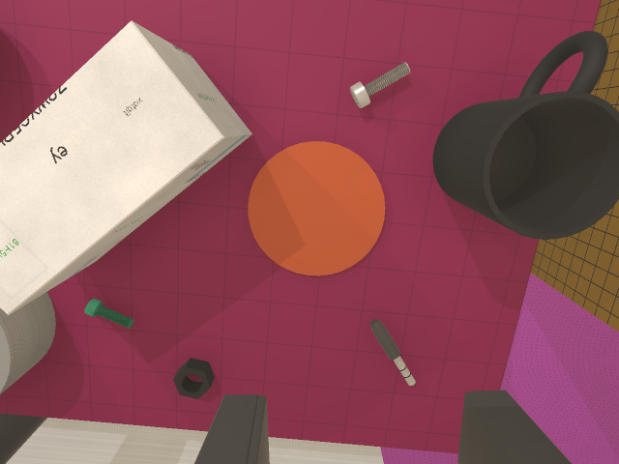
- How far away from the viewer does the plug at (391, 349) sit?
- Around 0.299 m.
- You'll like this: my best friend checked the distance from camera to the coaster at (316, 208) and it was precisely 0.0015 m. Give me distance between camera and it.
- I think there's been a mix-up: it looks like 0.278 m, not 0.0015 m.
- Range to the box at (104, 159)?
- Around 0.187 m.
